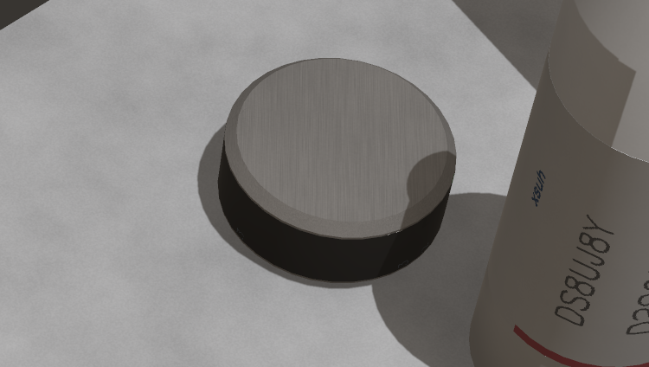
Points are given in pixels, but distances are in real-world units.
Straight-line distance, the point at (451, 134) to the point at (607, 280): 5 in.
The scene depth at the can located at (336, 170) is 35.3 in.
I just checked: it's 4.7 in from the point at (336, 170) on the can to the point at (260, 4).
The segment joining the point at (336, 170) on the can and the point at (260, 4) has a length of 4.7 in.
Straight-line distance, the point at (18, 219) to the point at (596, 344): 8.6 in.
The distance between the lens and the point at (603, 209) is 31 in.
